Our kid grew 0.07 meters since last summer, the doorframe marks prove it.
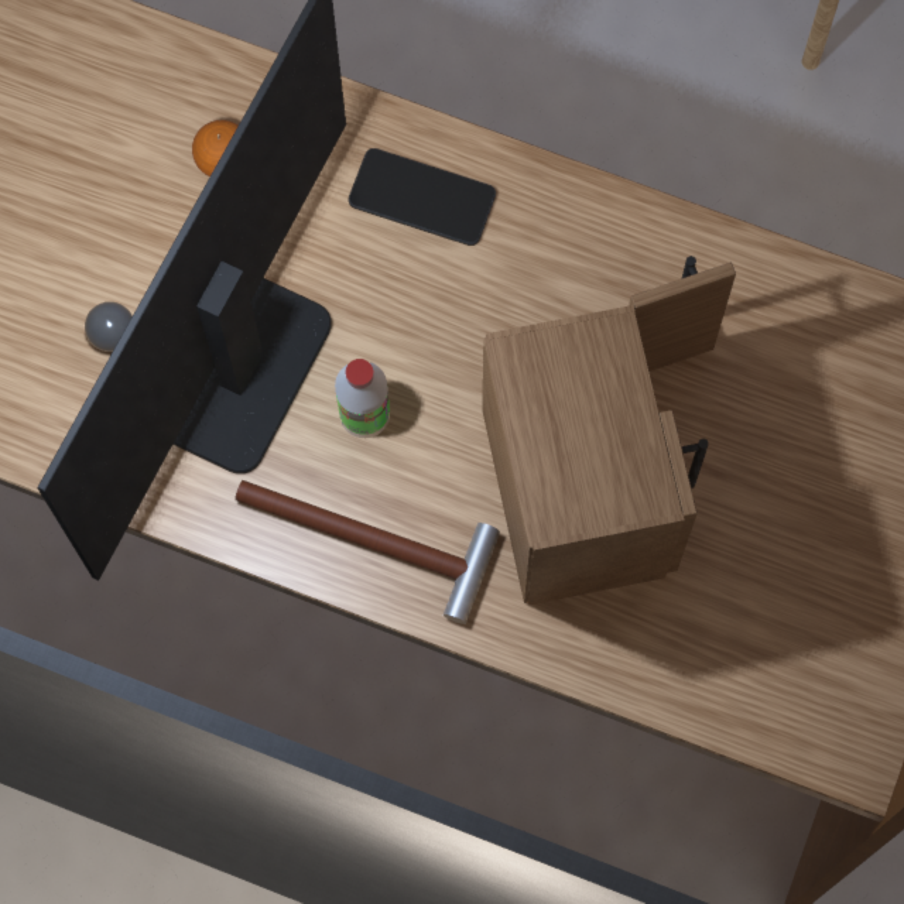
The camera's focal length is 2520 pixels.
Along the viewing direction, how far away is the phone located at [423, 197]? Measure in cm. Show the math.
Real span ≈ 7.6 cm
Opposite edges: (412, 226), (432, 165)
Apparent span = √((432 - 412)² + (226 - 165)²) = 64 px
Distance from the camera = focal length · real span / apparent span = 2520 · 7.6 / 64 = 299.2 cm
